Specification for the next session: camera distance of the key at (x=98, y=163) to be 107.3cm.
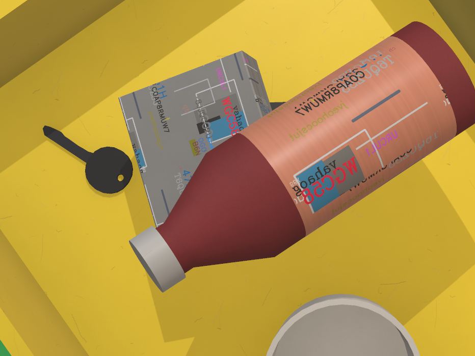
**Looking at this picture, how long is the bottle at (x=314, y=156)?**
Approximately 18.2cm.

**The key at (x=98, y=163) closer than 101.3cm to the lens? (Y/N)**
Y.

